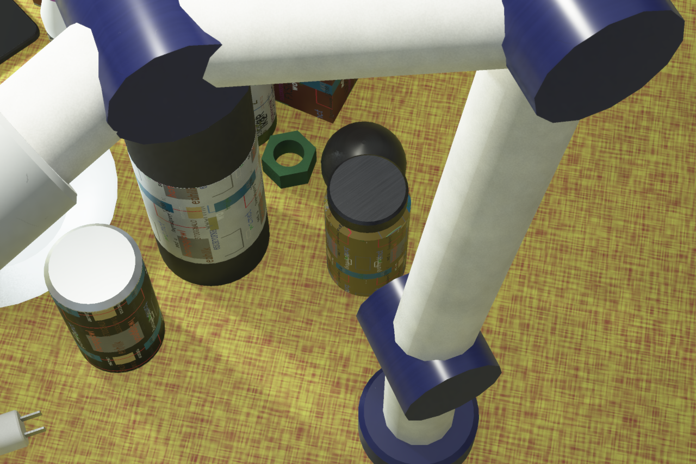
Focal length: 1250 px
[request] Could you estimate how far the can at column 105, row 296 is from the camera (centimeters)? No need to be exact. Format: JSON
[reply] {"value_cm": 83}
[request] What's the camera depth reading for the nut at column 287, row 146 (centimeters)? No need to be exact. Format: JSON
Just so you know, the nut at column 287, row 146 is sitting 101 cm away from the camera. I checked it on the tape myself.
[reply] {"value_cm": 101}
